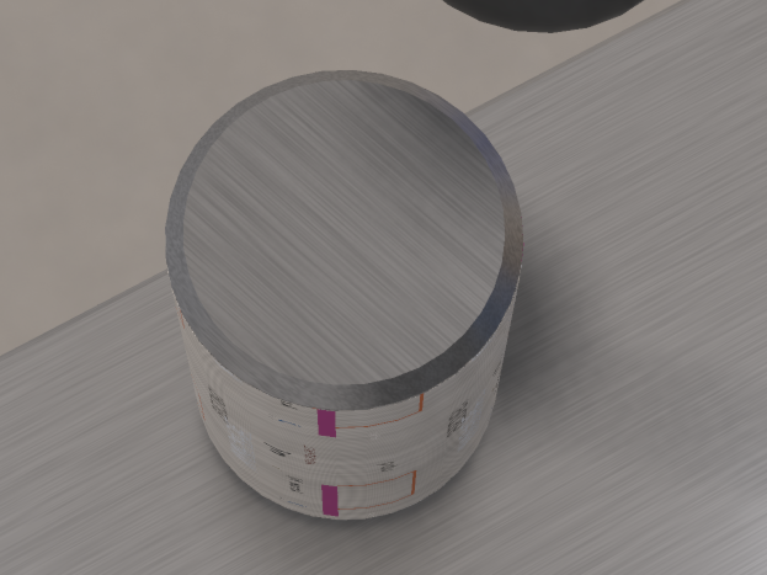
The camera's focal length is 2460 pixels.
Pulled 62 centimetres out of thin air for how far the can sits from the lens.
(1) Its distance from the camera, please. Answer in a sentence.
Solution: The z-distance from the camera to the can is 50 centimetres.
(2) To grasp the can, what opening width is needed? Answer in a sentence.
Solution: The width of the can is 7.1 centimetres.
